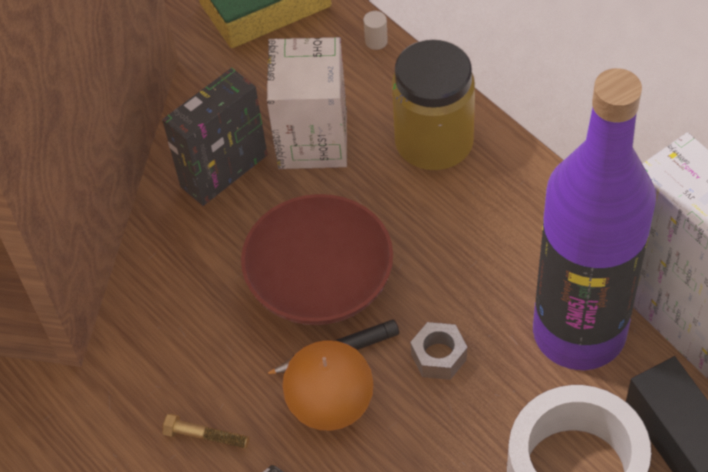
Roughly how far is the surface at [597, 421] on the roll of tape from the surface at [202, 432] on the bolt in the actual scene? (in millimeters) 300
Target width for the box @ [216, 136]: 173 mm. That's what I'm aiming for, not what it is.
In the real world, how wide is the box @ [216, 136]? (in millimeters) 86
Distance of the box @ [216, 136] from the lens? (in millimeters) 1161
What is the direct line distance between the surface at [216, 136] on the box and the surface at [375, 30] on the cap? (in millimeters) 202
